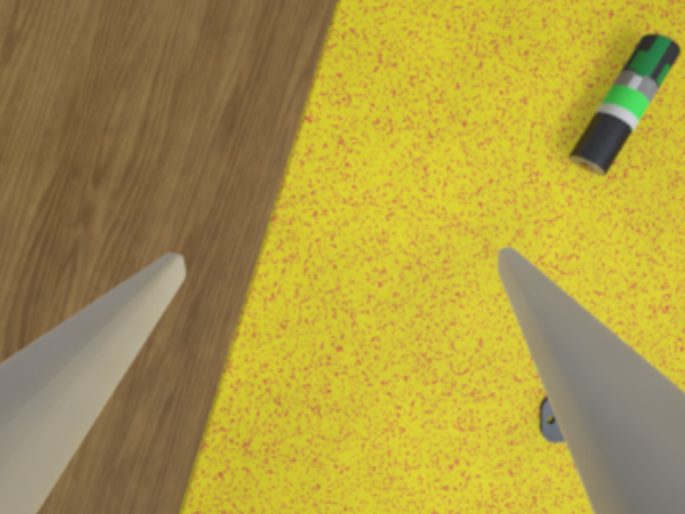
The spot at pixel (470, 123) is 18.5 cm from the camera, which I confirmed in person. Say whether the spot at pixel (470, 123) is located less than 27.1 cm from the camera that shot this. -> yes
